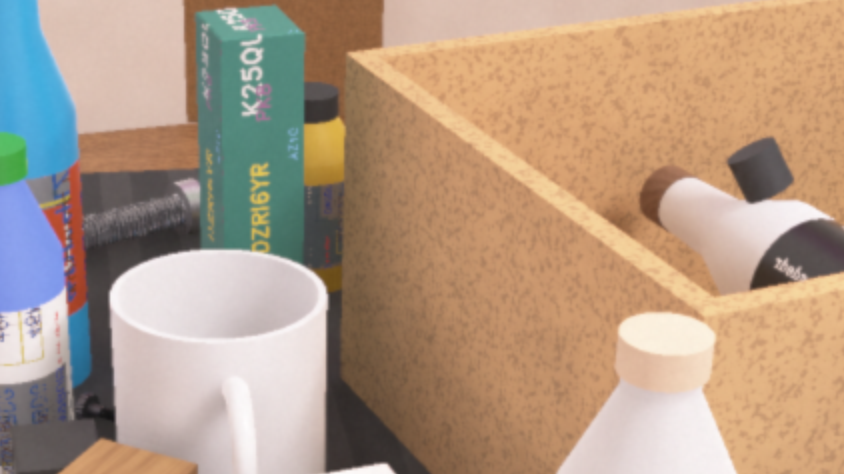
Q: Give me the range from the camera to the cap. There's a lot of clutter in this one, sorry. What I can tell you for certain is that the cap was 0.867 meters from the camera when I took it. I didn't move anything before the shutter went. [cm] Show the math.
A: Depth ≈ 86.7 cm, as given
So the depth is 86.7 cm.
